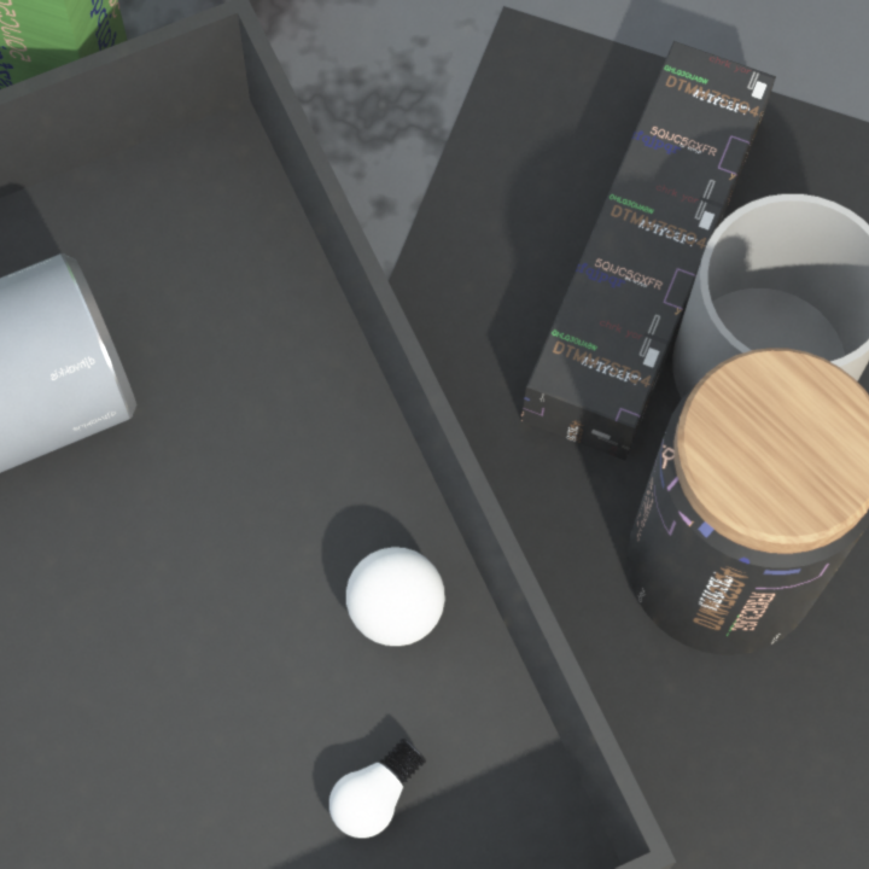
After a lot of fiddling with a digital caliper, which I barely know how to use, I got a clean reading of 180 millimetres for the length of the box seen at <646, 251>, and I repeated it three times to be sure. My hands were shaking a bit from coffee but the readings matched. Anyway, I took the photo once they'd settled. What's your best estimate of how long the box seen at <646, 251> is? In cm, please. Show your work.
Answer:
Actual size: about 18.0 cm (your figure)
Answer: 18.0 cm
